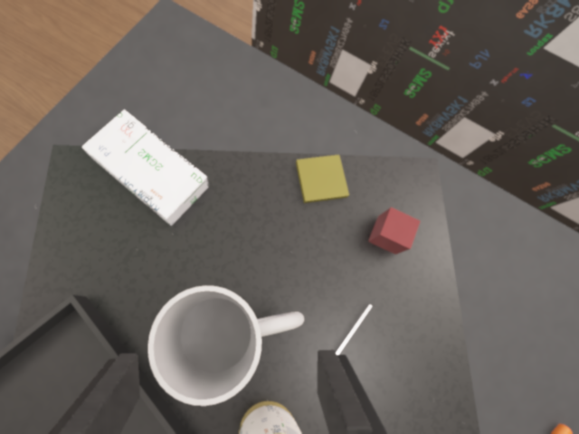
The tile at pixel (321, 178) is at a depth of 13.8 in.
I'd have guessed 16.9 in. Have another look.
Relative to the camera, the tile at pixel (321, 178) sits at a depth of 13.8 in.
